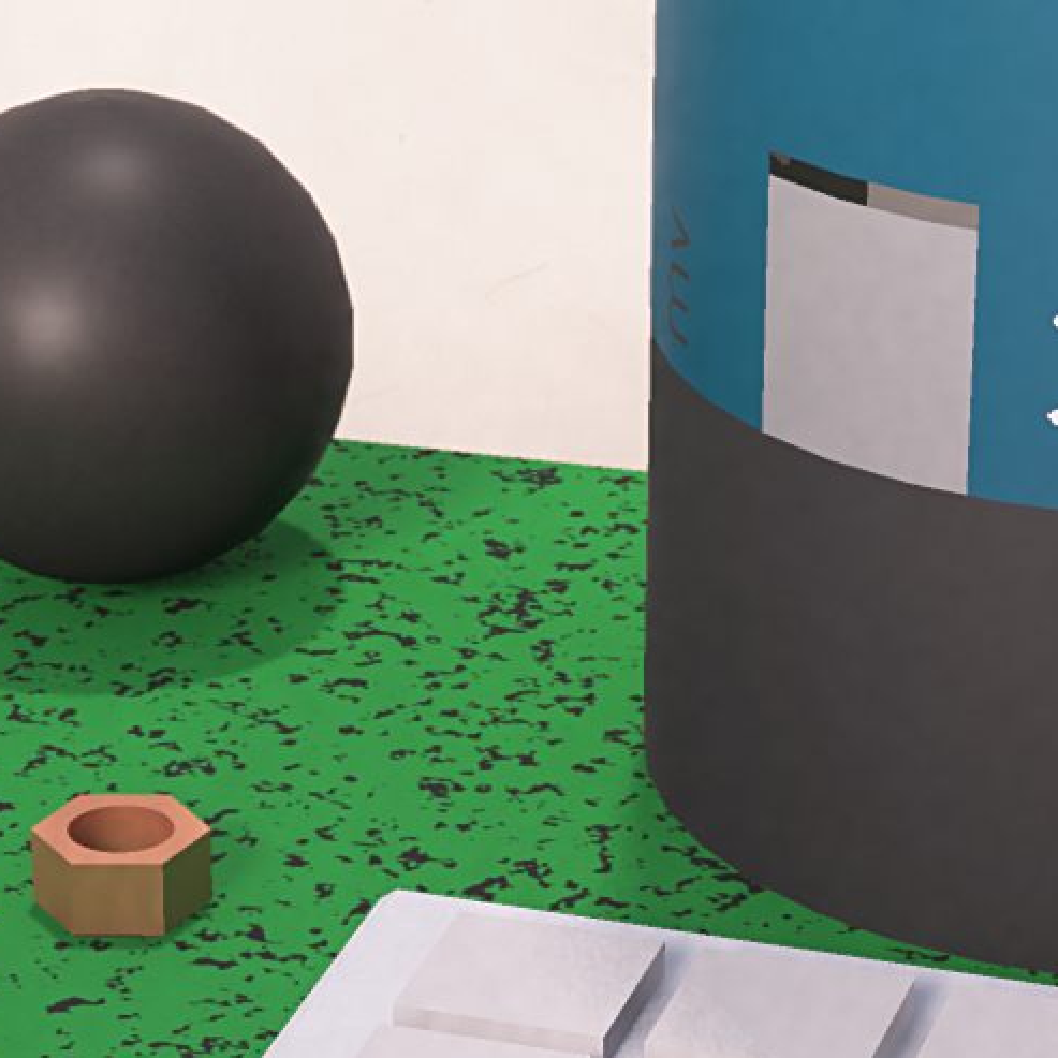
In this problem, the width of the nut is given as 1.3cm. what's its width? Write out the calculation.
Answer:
Actual size = 1.3 cm (as stated)
So the width is 1.3 cm.
